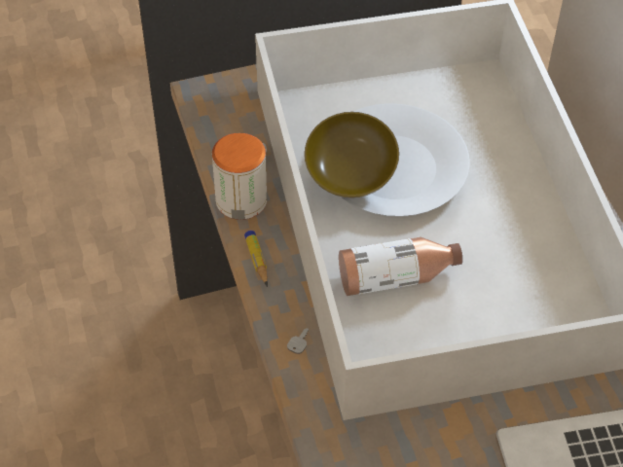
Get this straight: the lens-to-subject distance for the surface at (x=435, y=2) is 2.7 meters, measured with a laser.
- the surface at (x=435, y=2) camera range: 2.7 meters
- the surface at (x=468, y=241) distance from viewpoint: 2.1 meters
